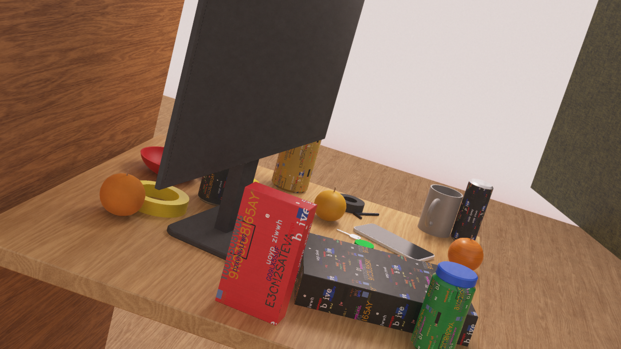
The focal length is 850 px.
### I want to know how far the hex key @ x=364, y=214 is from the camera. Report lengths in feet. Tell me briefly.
Estimated at 5.9 feet.

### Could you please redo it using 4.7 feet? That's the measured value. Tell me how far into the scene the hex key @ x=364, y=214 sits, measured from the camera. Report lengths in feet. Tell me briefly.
That's given as 4.7 feet.

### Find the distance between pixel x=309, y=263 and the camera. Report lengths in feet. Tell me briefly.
The camera is 3.4 feet from pixel x=309, y=263.

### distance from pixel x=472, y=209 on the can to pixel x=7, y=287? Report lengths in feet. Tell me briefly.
2.4 feet

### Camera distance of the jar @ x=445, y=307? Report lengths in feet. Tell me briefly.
3.2 feet from the camera.

